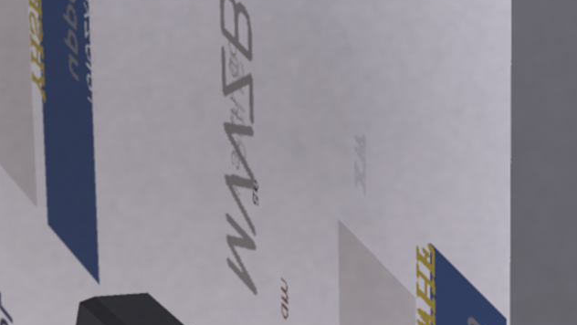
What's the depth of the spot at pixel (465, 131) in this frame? 0.575 m
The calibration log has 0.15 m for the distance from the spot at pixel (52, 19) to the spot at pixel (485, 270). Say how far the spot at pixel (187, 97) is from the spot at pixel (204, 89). 0.008 m
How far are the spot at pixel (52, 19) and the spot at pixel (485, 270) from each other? 0.15 m
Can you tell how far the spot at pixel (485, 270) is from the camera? 0.584 m
